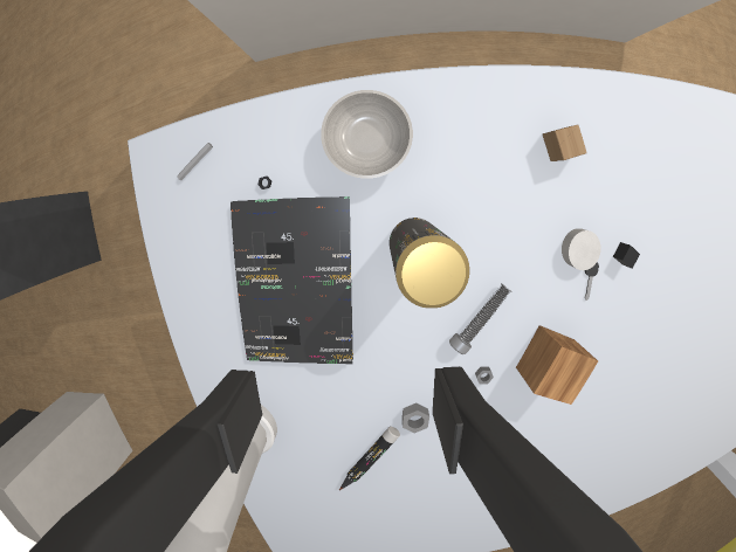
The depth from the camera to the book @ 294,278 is 373 mm.
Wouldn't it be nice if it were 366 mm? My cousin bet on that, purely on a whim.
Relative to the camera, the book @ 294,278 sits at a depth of 373 mm.
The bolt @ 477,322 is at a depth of 375 mm.
